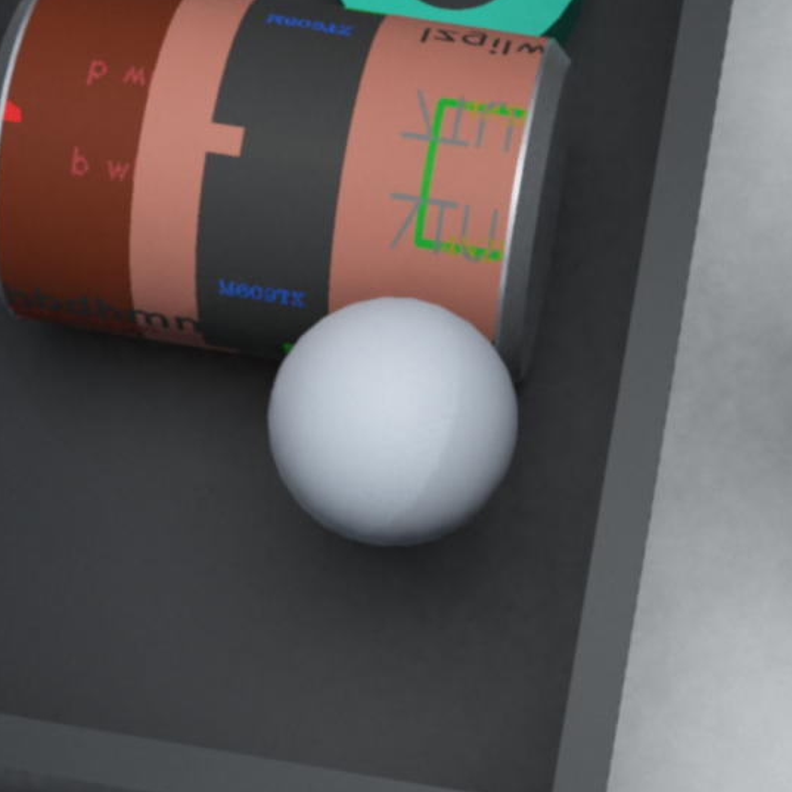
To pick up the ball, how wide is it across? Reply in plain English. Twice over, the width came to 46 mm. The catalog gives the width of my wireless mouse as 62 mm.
It's 46 mm, as stated.
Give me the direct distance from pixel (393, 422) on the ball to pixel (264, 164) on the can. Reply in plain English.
It comes to 63 mm.
